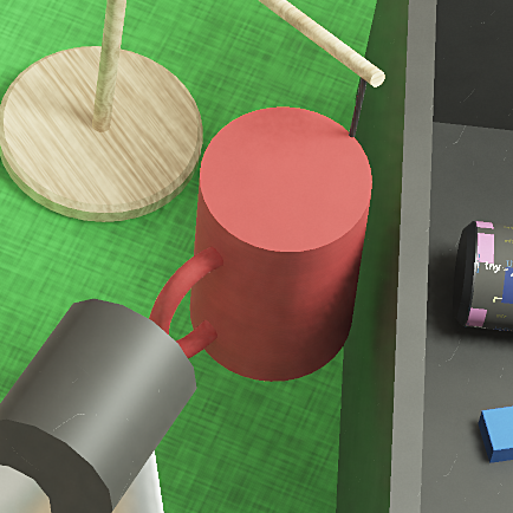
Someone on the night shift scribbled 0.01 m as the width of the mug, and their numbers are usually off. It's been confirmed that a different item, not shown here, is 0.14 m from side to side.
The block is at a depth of 1.8 m.
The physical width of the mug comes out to 0.08 m.
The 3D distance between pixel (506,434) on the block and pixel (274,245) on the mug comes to 0.25 m.
